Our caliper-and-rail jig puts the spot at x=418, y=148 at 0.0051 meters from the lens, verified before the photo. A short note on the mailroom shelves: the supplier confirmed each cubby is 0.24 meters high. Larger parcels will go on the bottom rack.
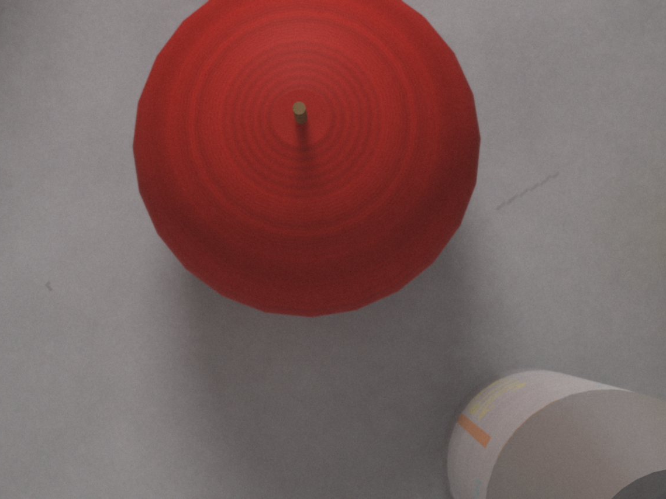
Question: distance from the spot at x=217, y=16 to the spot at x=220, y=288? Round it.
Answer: approx. 0.06 meters

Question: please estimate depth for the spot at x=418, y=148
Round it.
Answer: That 0.0051 meters doesn't fit this picture. I'd estimate 0.23 meters.

